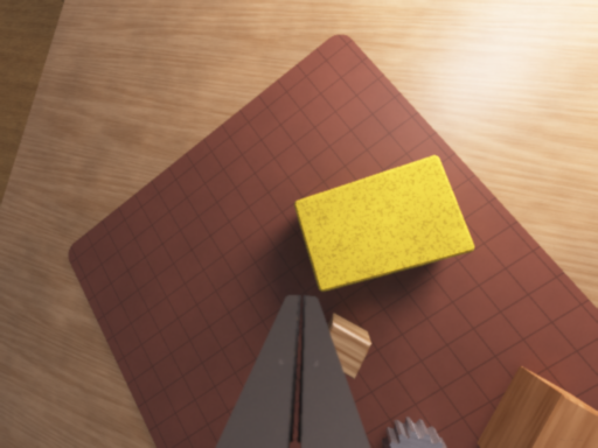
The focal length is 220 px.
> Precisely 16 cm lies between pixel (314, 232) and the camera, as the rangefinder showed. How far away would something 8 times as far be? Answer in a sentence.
It works out to 128 cm.
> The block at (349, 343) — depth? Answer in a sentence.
It's 16 cm away.
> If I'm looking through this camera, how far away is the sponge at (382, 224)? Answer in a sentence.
The depth is 15 cm.
